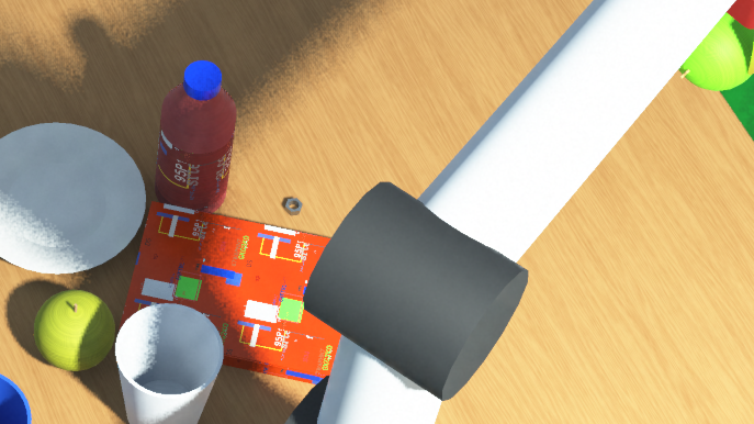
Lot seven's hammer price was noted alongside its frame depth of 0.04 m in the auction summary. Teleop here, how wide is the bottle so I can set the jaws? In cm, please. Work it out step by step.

Distance from the camera ≈ 228.2 cm
Opposite edges: (160, 130), (232, 140)
Size in pixels = √((232 - 160)² + (140 - 130)²) = 73 px
Focal length ≈ 2820 px
Actual size = distance from the camera · size in pixels / focal length = 228.2 · 73 / 2820 = 5.9 cm
